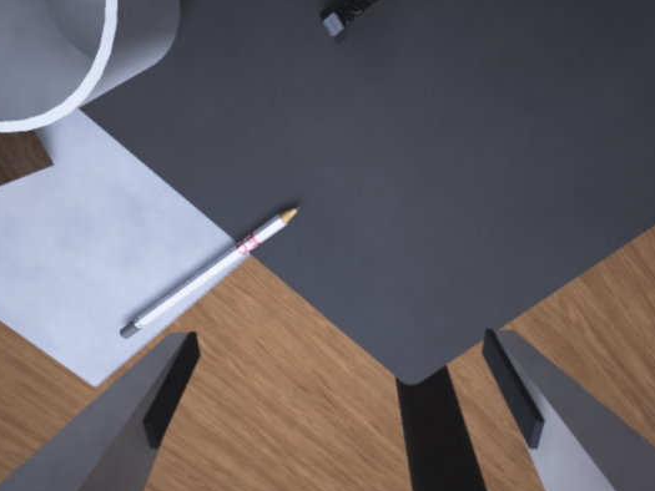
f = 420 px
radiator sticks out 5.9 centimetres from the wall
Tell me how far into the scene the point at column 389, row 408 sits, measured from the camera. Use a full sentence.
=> Measured from the camera, the point at column 389, row 408 is 109.6 centimetres away.
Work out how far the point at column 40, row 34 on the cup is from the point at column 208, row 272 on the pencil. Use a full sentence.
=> The vector from the point at column 40, row 34 on the cup to the point at column 208, row 272 on the pencil has a length of 13.1 centimetres.
